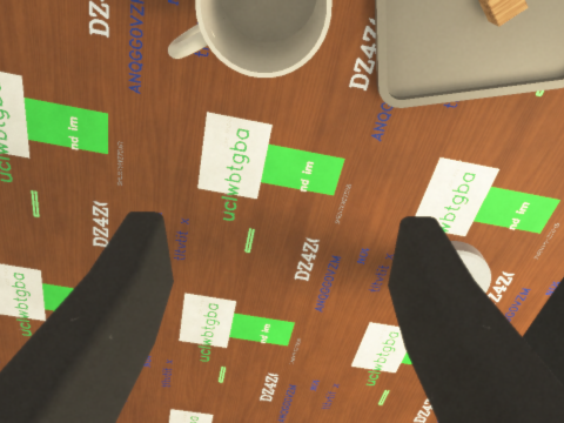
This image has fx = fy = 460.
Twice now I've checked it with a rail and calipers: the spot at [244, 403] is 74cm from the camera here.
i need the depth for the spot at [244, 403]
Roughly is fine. 74cm
